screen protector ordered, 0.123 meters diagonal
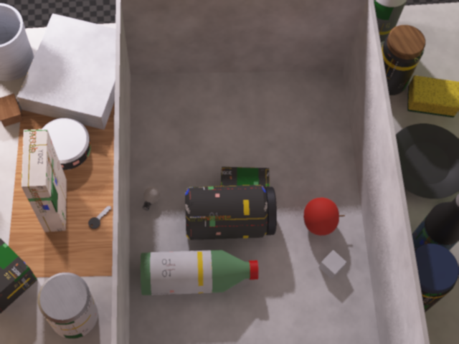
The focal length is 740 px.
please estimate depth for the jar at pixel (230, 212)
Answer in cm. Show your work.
True size ~ 8.2 cm
Opposite edges: (230, 185), (231, 238)
Apparent size = sqrt((231 - 230)**2 + (238 - 185)**2) = 53 px
Depth = focal length * true size / apparent size = 740 * 8.2 / 53 = 114.5 cm
